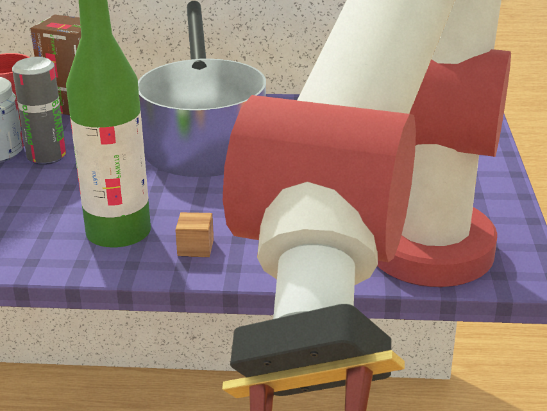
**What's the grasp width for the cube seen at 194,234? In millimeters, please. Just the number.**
41

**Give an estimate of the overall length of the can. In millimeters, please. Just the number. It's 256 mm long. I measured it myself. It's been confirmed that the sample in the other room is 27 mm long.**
256

